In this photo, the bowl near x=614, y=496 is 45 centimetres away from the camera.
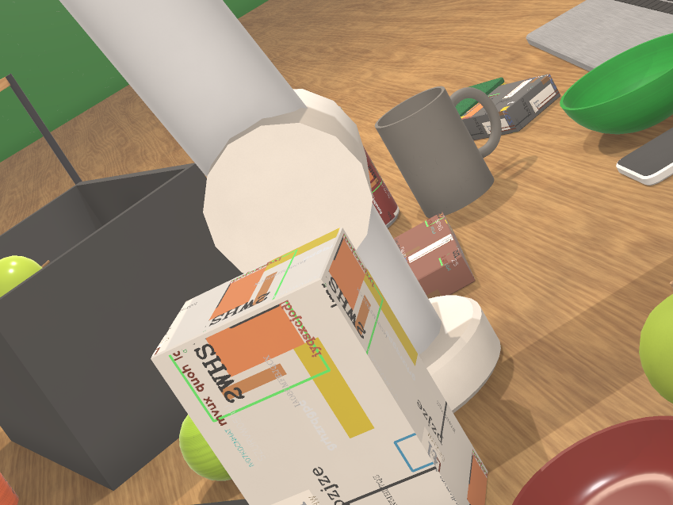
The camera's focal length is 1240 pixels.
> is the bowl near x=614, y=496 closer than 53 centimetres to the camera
yes
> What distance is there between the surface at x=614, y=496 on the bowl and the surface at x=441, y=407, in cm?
It comes to 8 centimetres.
